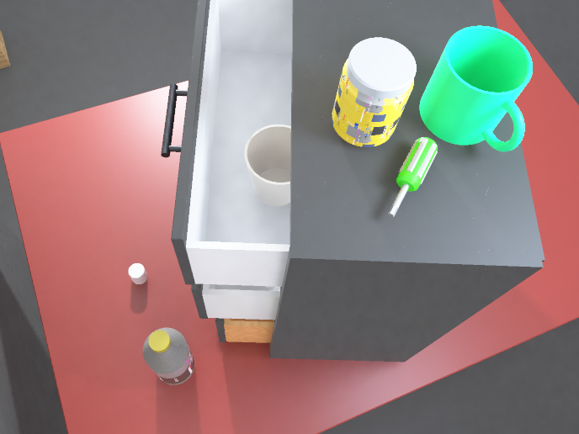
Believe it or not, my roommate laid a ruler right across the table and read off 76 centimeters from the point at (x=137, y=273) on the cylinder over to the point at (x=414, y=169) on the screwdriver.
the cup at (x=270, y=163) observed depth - 89.9 centimeters
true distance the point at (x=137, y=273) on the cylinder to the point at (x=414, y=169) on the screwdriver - 76 centimeters
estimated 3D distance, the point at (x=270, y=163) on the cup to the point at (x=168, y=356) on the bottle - 39.9 centimeters
